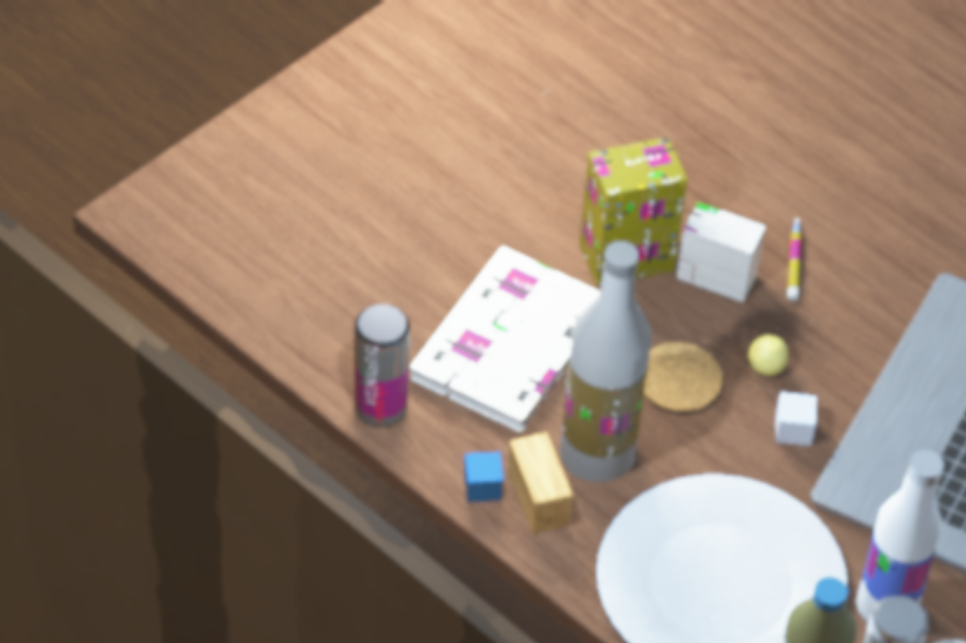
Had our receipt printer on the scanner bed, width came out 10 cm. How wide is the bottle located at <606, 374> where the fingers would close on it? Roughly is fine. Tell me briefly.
Probably around 7 cm.
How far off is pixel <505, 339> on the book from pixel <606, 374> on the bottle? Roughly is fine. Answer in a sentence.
My estimate is 24 cm.
